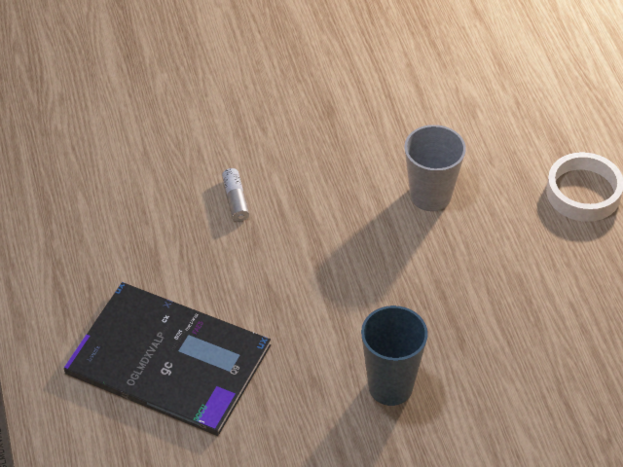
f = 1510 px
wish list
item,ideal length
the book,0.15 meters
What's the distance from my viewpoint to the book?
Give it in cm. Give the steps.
Actual size ≈ 19.6 cm
Edges: (92, 325), (245, 388)
Size in the image = √((245 - 92)² + (388 - 325)²) = 165 px
Distance = focal length · actual size / size in the image = 1510 · 19.6 / 165 = 179.4 cm
